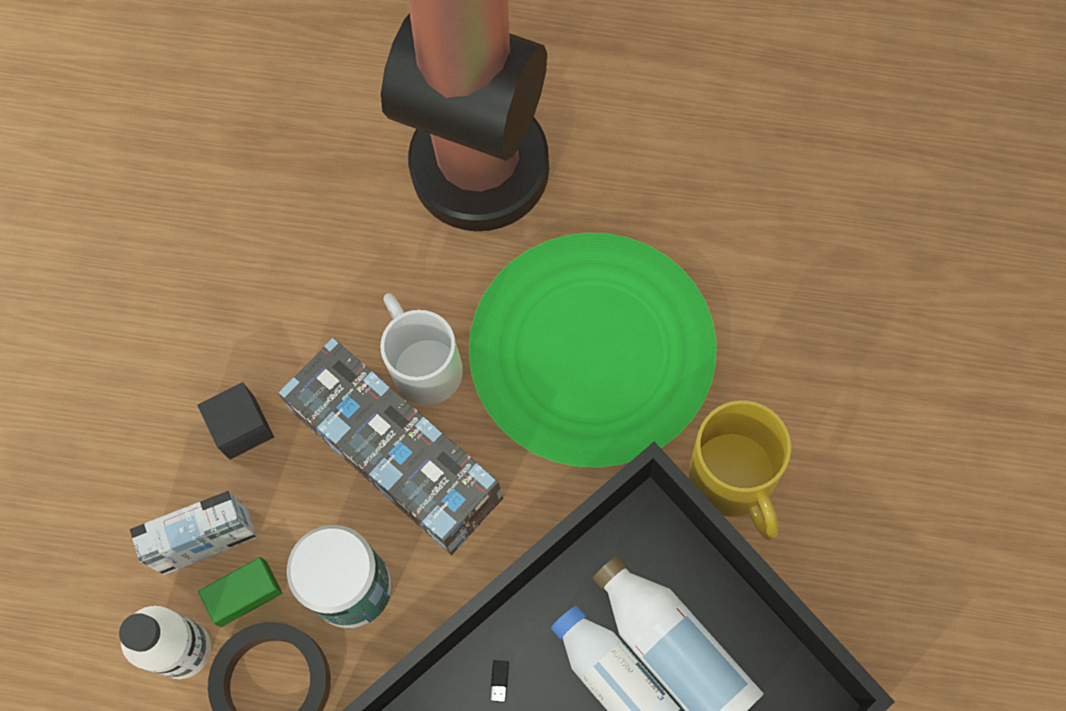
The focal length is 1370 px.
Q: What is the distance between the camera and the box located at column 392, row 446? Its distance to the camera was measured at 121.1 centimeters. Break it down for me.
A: Distance from the camera = 121.1 cm, as given
There's nothing to calculate: the depth is 121.1 cm.
